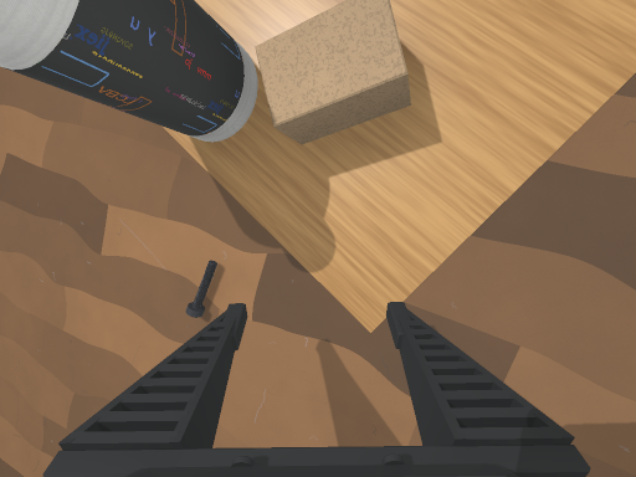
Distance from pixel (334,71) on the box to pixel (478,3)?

82 millimetres.

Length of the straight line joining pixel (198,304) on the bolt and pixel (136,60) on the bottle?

140 millimetres.

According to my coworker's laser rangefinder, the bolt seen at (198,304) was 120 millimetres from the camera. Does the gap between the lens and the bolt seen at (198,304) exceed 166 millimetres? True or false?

False.

